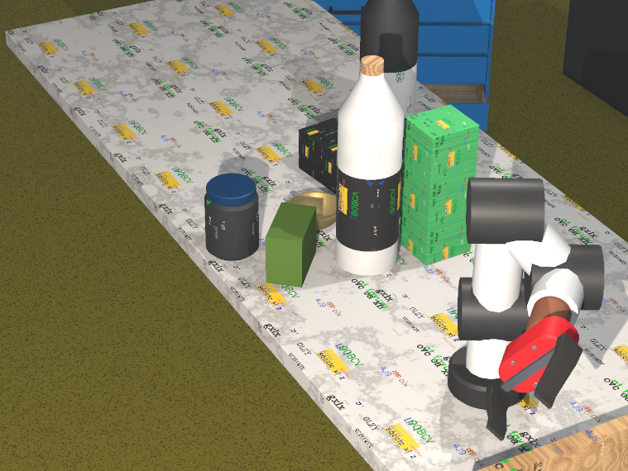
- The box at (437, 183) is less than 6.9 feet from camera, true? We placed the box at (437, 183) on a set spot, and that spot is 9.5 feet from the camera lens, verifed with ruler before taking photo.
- nope
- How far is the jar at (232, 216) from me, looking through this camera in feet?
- The depth is 9.6 feet.
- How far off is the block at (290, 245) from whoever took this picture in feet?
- The depth is 9.4 feet.
